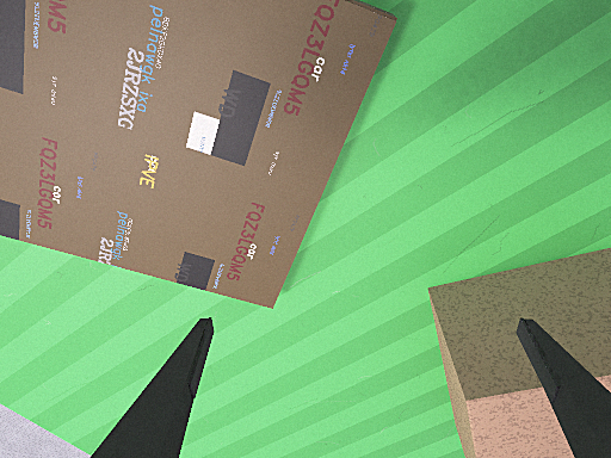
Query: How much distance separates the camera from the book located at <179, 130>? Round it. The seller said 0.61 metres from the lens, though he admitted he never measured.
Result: about 0.19 metres
